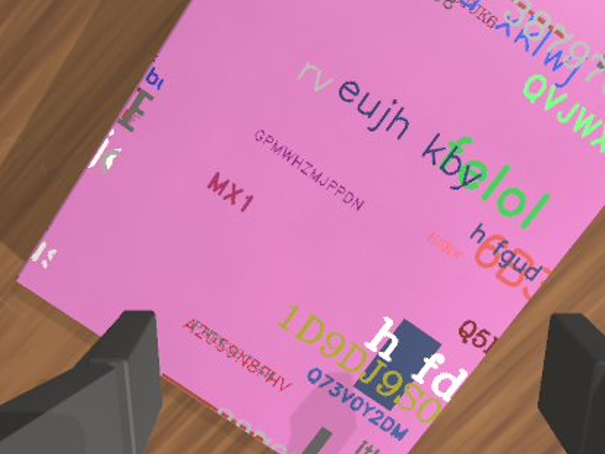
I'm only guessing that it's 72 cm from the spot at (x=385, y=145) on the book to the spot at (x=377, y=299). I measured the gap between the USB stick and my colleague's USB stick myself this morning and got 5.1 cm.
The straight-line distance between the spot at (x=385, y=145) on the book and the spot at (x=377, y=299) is 5.2 cm.
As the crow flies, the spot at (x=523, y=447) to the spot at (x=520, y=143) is 11.6 cm.
